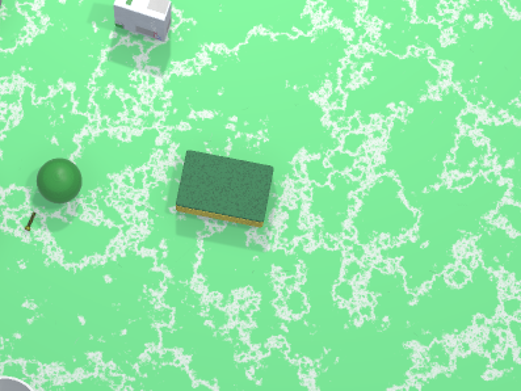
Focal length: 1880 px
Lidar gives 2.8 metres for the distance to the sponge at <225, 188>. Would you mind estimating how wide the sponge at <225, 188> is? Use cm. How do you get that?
Depth = 280.0 cm, as given
Edge pixels: (218, 218), (230, 157)
Size in pixels = √((230 − 218)² + (218 − 157)²) = 62 px
True size = depth × size in pixels ÷ focal length = 280.0 × 62 ÷ 1880 = 9.2 cm
